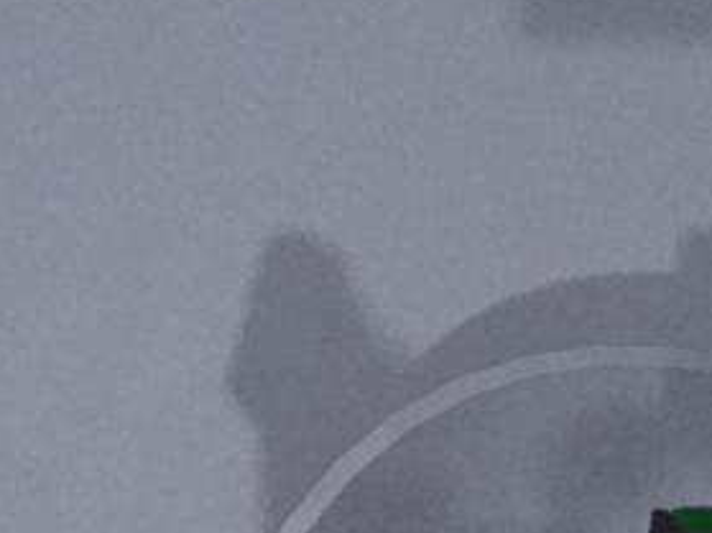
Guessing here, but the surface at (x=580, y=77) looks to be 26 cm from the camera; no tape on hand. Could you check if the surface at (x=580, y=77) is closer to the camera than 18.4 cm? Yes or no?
no

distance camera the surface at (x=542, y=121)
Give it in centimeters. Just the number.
22

